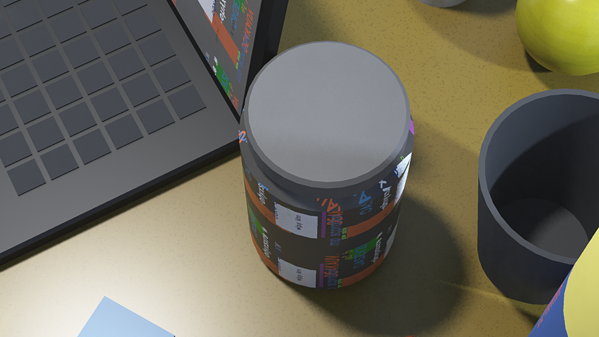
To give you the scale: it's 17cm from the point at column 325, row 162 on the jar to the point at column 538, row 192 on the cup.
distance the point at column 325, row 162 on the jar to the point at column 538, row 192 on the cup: 17cm
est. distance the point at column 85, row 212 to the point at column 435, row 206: 18.6cm
